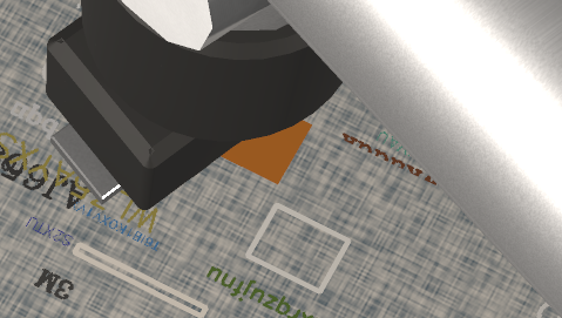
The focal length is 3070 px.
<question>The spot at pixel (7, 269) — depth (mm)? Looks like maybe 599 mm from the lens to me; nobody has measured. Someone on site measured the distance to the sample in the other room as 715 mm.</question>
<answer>1823 mm.</answer>
